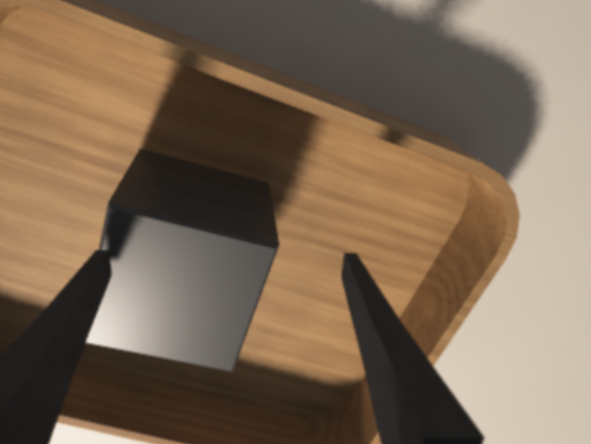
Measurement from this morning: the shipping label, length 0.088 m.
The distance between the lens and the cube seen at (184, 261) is 0.158 m.
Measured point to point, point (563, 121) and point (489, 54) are 0.049 m apart.
